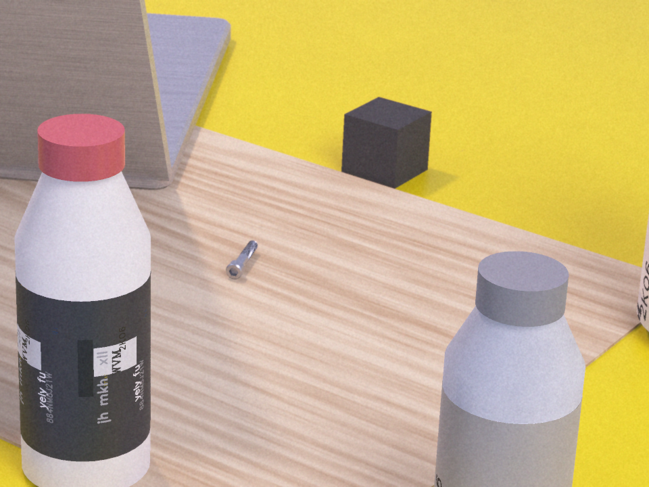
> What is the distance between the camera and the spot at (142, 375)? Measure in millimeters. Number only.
685
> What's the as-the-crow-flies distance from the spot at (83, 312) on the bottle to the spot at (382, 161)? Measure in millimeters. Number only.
325
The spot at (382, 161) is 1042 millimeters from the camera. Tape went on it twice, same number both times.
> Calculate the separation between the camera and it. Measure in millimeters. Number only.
1042
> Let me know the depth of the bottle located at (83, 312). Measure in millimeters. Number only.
717
